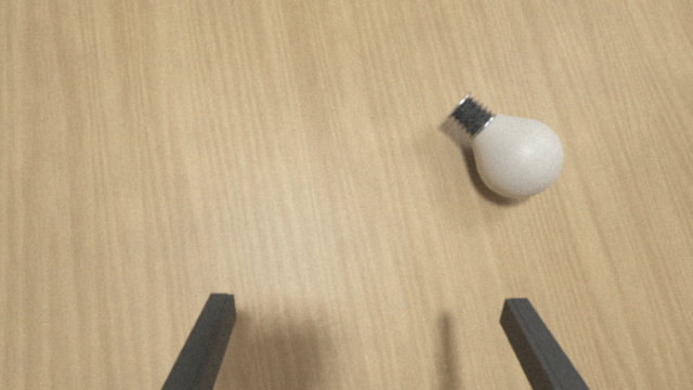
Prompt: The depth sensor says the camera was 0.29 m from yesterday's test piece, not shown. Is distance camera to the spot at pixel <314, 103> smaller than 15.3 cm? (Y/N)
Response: N

